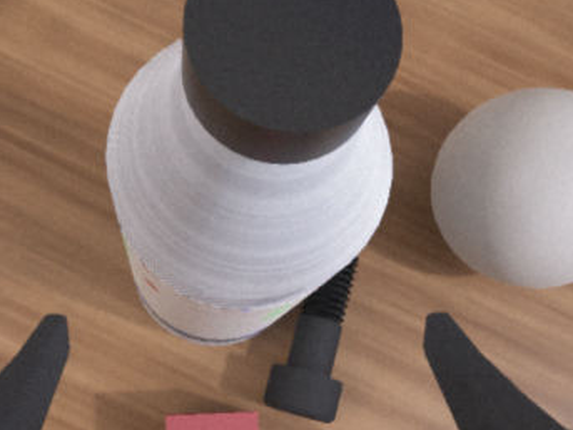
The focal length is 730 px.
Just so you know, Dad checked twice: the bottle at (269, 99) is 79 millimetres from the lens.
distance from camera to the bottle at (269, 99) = 79 millimetres
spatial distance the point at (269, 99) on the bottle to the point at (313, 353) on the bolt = 129 millimetres
